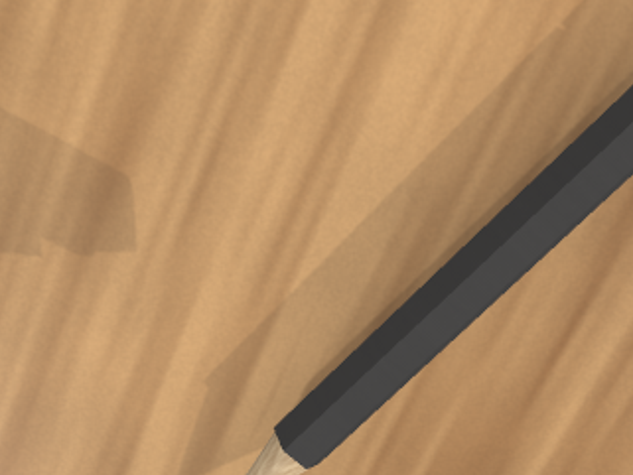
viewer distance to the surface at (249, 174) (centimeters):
15.6
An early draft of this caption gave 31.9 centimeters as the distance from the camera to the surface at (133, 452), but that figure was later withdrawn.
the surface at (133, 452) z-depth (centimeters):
17.4
